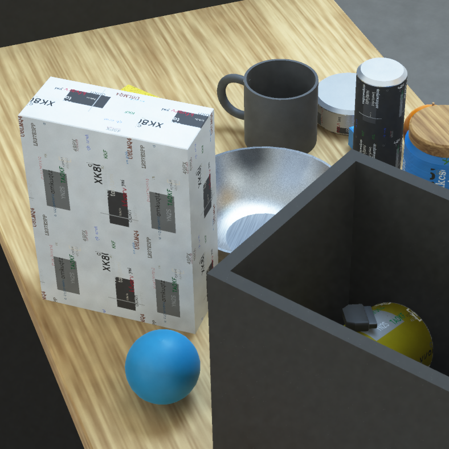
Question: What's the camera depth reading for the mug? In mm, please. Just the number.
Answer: 1507

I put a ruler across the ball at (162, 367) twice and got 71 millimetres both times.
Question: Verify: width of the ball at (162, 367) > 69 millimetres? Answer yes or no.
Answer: yes

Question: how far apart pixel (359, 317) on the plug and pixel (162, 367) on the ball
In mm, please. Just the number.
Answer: 206

